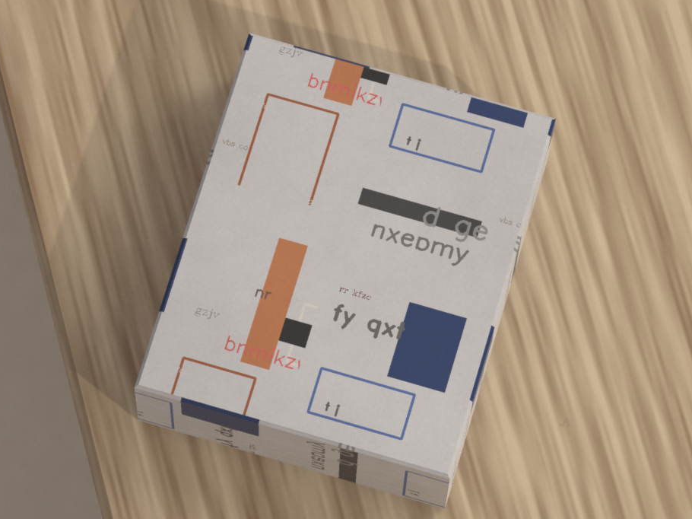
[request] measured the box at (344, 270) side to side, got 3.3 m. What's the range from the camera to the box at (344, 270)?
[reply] roughly 0.912 m
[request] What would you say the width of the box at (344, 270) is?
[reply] About 0.076 m, going by the photo. Is 3.3 m a typo?
